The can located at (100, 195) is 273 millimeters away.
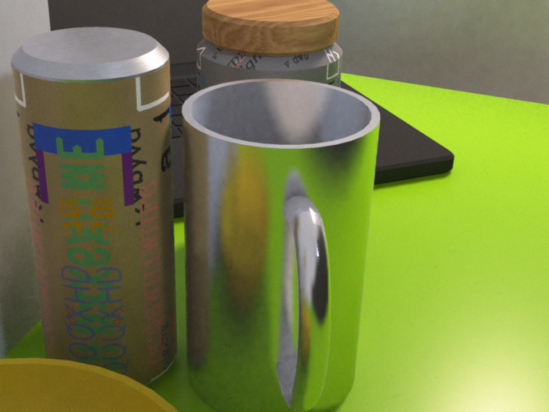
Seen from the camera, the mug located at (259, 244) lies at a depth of 270 millimeters.
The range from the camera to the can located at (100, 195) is 273 millimeters.
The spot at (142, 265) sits 292 millimeters from the camera.
